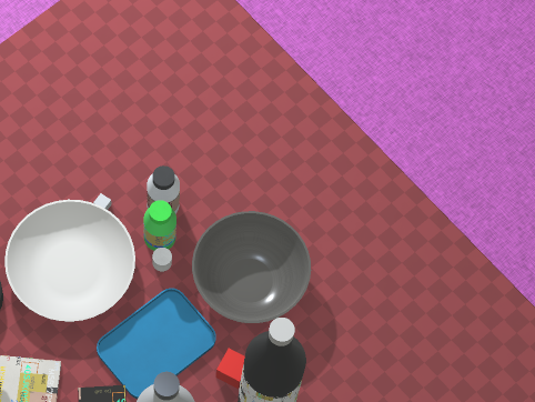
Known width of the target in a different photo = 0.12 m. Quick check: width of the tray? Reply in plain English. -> The physical width of the tray comes out to 0.14 m.
